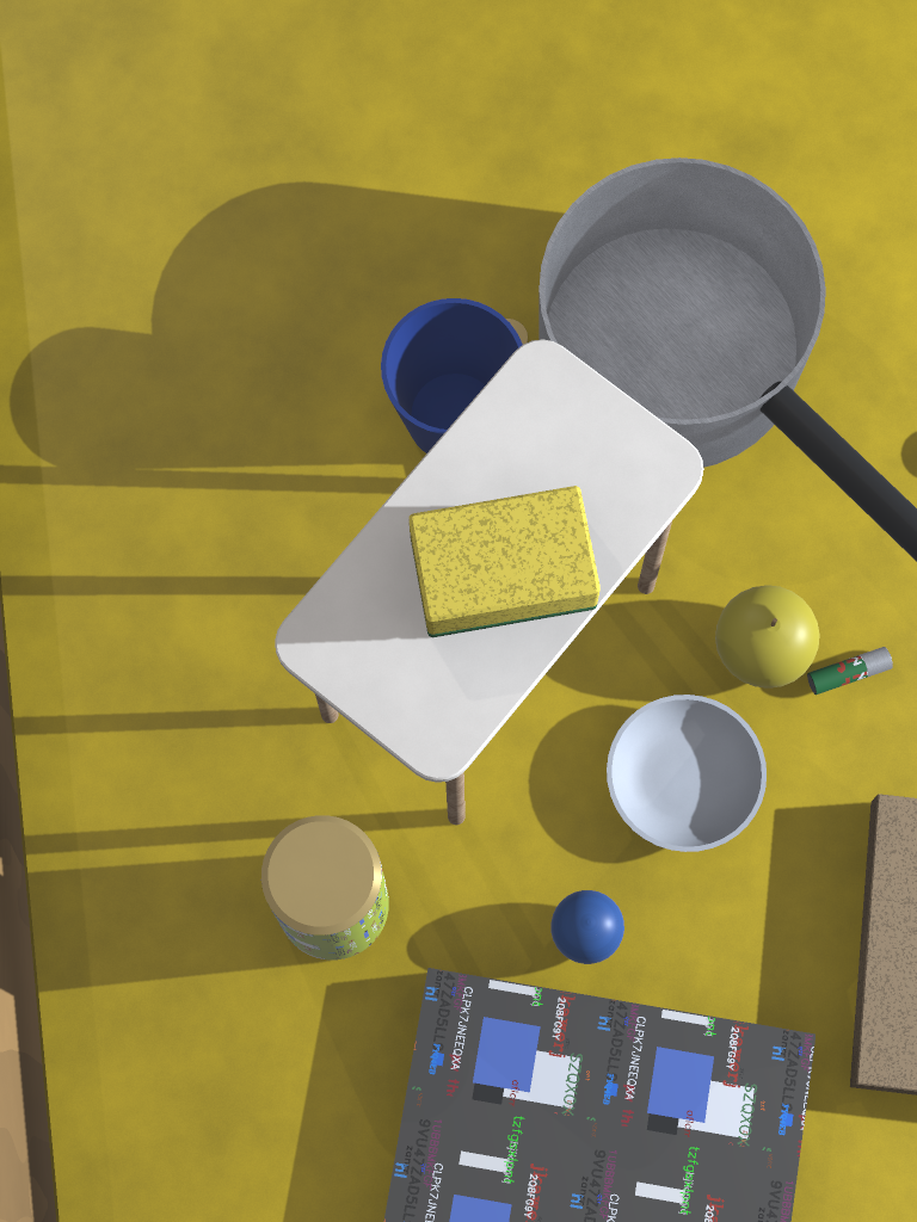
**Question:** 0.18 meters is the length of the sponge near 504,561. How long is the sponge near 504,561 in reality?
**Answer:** 0.18 meters.

